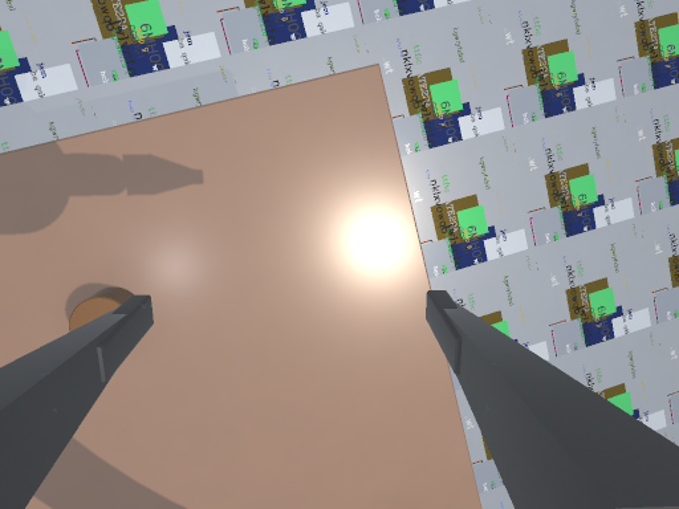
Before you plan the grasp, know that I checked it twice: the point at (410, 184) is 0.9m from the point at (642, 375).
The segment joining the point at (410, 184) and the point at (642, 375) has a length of 0.9m.
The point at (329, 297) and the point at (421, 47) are 0.929m apart.
